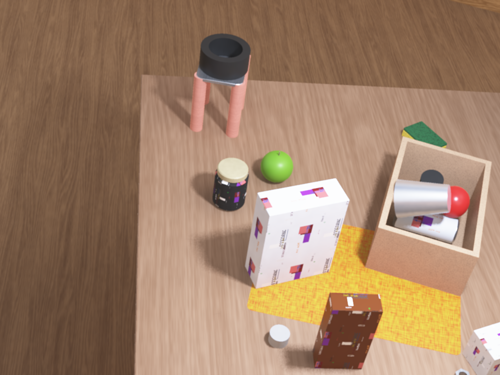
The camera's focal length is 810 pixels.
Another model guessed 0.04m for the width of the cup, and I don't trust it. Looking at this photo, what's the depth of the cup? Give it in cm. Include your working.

True size ≈ 6.7 cm
Opposite edges: (422, 182), (422, 215)
Apparent size = 215 − 182 = 33 px
Depth = focal length × true size / apparent size = 810 × 6.7 / 33 = 164.5 cm
